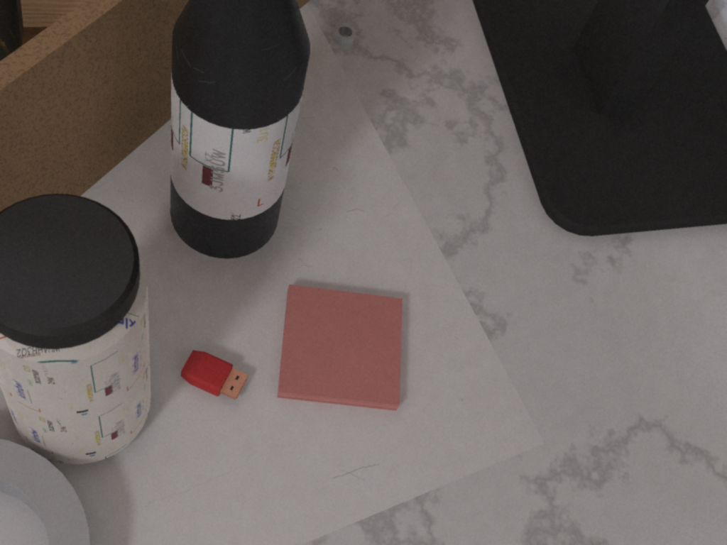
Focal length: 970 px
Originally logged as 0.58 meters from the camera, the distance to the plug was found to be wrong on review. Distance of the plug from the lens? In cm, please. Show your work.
Physical span: about 3.1 cm
Opposite edges: (185, 362), (242, 388)
Span in pixels = sqrt((242 - 185)^2 + (388 - 362)^2) = 63 px
Distance = focal length * physical span / span in pixels = 970 * 3.1 / 63 = 47.7 cm
